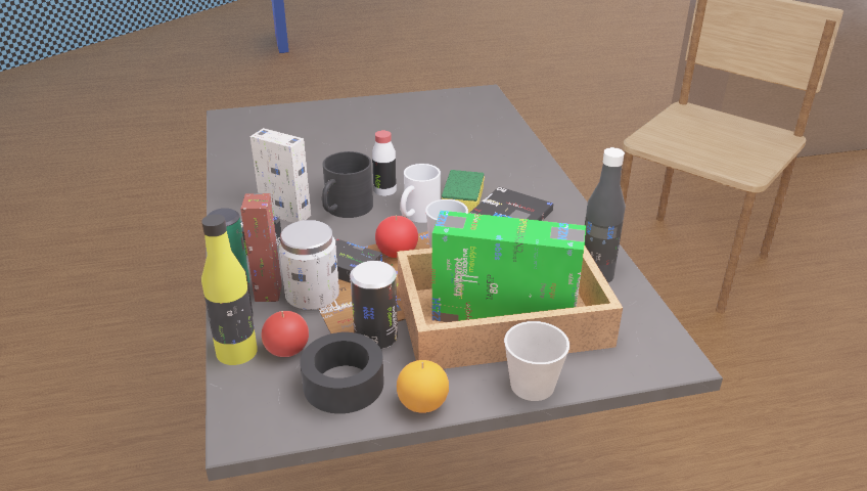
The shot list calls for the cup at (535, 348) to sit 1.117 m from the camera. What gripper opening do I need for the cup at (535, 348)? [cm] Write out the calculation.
Distance ≈ 105.5 cm
Edge pixels: (507, 361), (563, 361)
Apparent span = 563 - 507 = 56 px
Focal length ≈ 790 px
Real span = distance · apparent span / focal length = 105.5 · 56 / 790 = 7.5 cm
